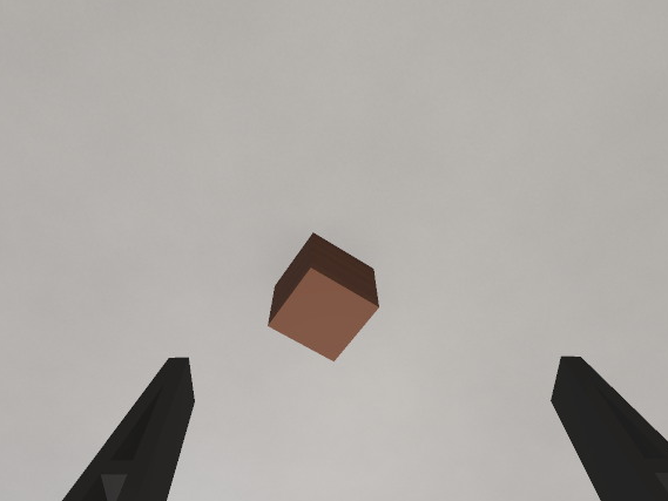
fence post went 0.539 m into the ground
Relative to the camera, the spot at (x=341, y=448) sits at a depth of 0.215 m.
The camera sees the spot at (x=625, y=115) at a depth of 0.159 m.
